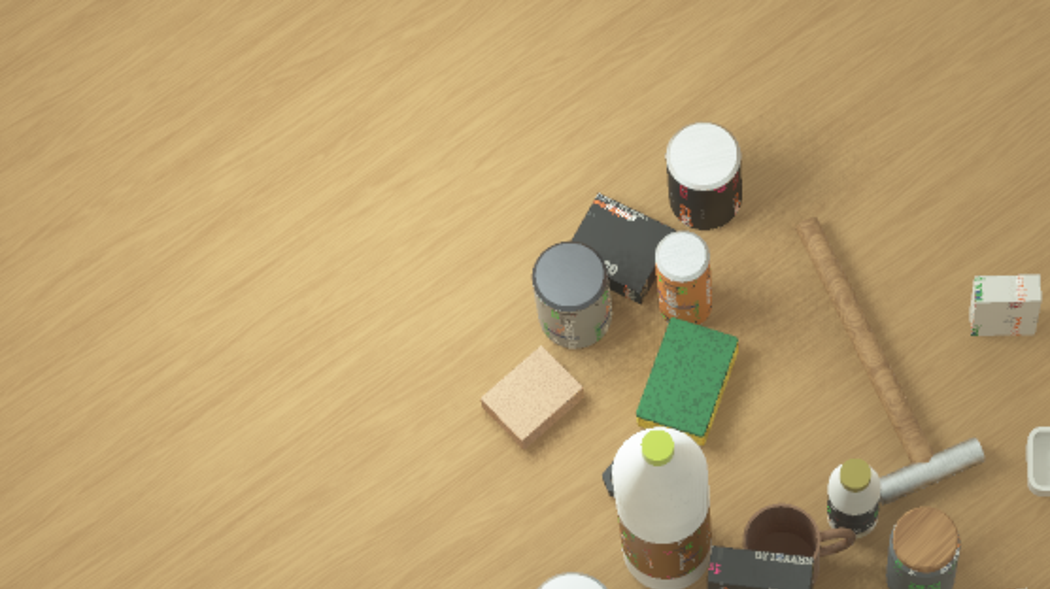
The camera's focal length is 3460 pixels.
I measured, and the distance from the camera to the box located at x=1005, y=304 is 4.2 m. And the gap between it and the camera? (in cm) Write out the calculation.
Distance from the camera: about 420.0 cm (given)
No estimate is needed, so the answer is 420.0 cm.
